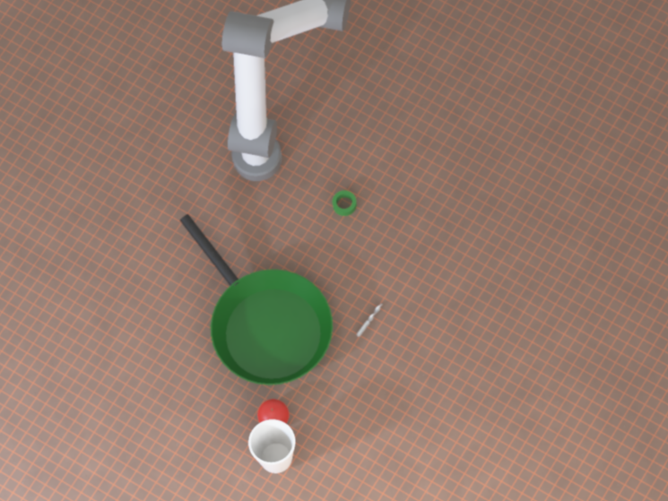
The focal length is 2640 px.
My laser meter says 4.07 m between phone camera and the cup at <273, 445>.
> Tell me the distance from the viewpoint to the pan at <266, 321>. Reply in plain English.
4.14 m.
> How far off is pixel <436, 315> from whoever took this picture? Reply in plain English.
The depth is 4.13 m.
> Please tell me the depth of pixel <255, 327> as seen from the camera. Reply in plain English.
The depth is 4.14 m.
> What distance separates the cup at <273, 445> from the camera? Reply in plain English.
According to the information above, 4.07 m.
